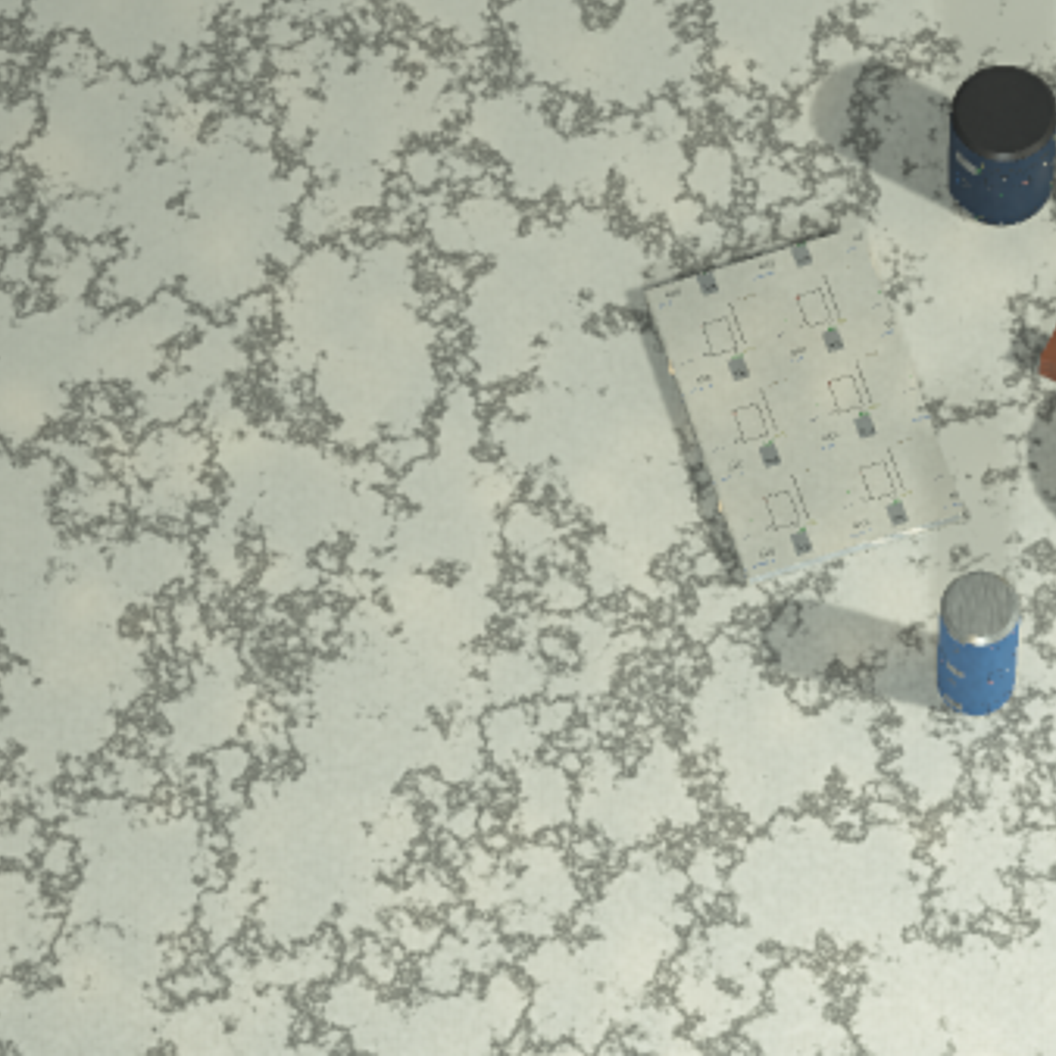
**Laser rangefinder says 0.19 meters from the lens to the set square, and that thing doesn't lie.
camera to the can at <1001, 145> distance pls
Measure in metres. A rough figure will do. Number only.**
4.7

